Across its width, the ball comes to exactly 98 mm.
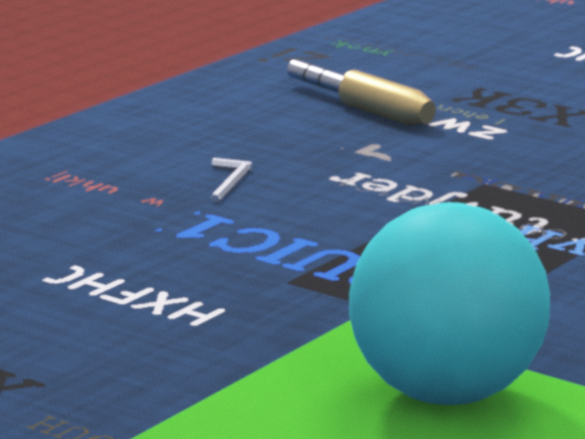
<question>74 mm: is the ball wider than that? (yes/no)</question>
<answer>Yes.</answer>
